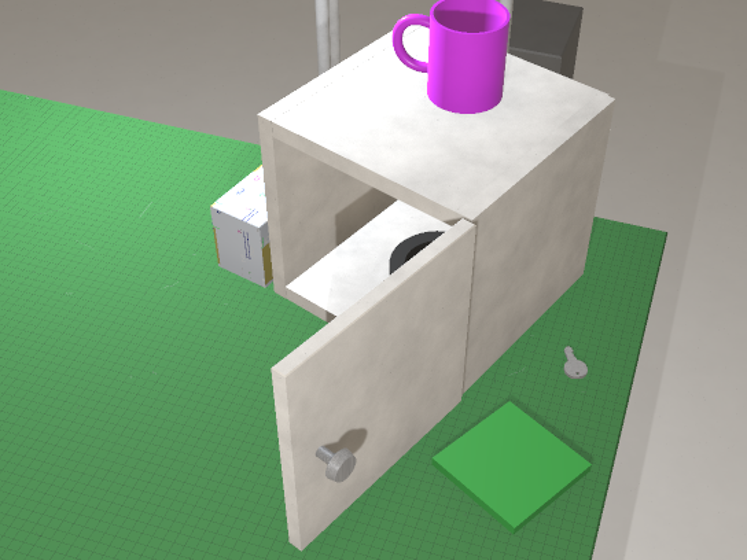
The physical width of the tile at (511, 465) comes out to 10.3 cm.
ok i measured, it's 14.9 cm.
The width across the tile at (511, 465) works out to 14.9 cm.
